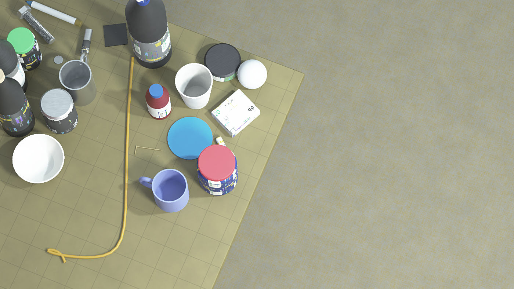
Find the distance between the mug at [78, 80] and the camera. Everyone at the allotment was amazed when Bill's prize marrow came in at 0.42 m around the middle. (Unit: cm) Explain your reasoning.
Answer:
True size ≈ 7.3 cm
Edge pixels: (61, 84), (92, 76)
Apparent size = √((92 - 61)² + (84 - 76)²) = 32 px
Focal length ≈ 1590 px
Depth = focal length × true size / apparent size = 1590 × 7.3 / 32 = 362.7 cm
